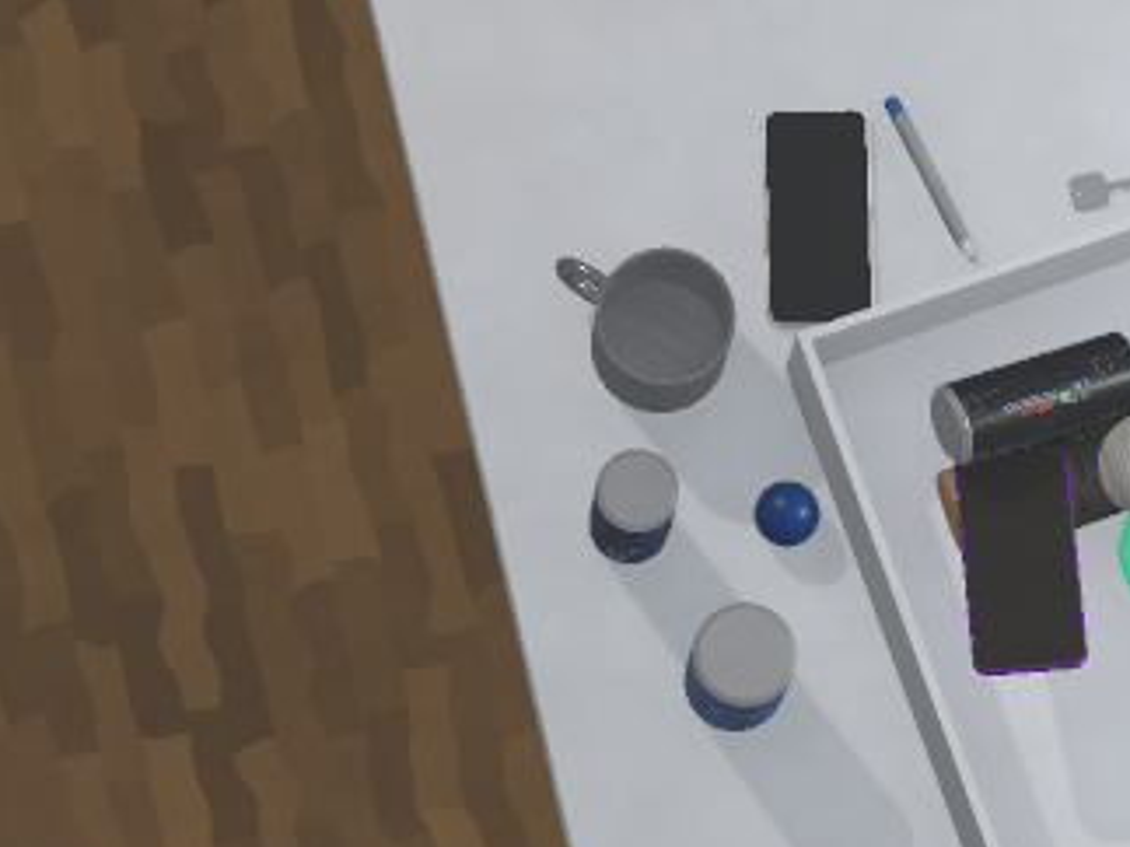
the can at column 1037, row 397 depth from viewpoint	452 cm.
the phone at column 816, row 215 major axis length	14 cm.
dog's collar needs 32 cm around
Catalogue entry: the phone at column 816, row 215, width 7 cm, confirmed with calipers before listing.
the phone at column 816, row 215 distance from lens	472 cm.
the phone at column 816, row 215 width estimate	7 cm.
